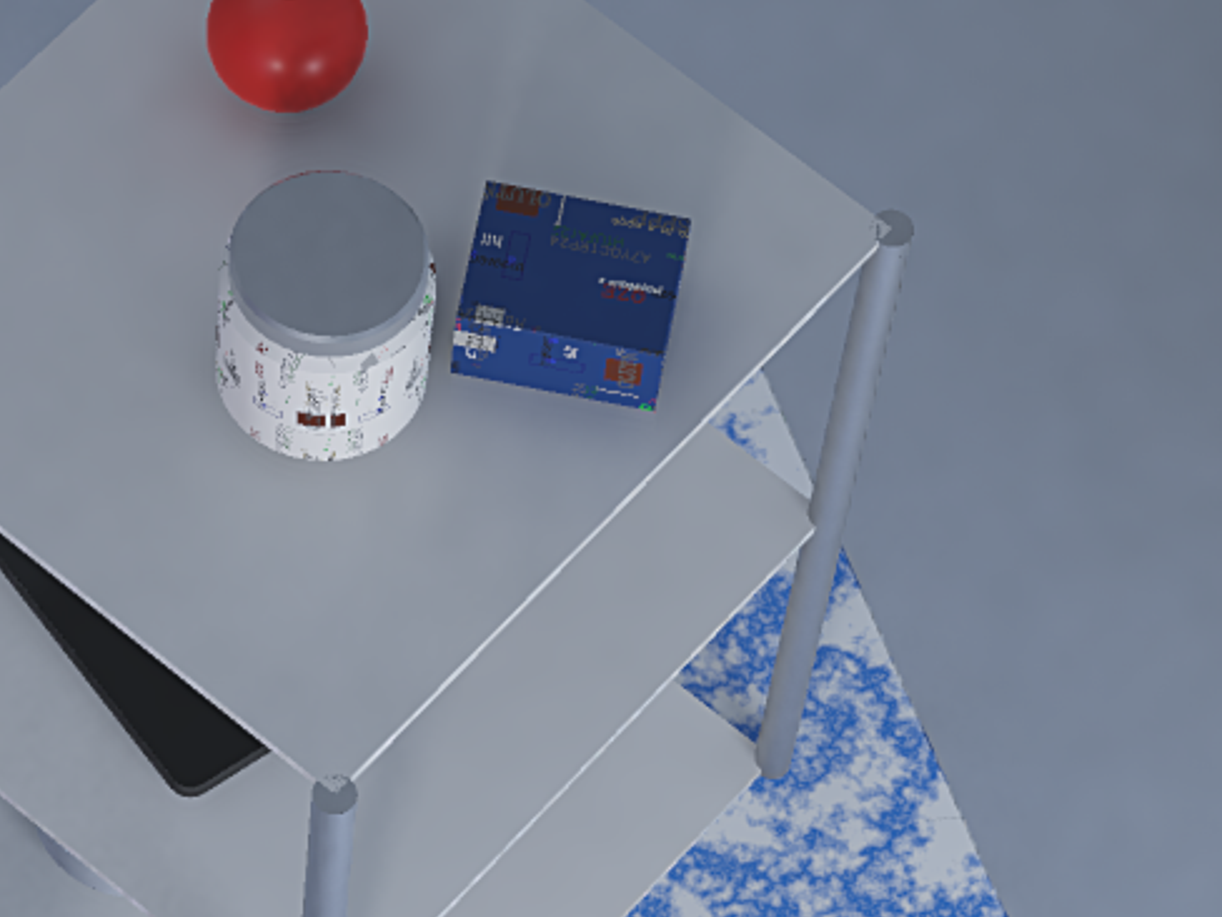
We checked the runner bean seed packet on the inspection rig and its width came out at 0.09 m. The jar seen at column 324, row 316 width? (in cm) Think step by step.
Depth ≈ 247.0 cm
Edge pixels: (217, 311), (433, 320)
Apparent size = √((433 - 217)² + (320 - 311)²) = 216 px
Focal length ≈ 6230 px
Real size = depth · apparent size / focal length = 247.0 · 216 / 6230 = 8.6 cm
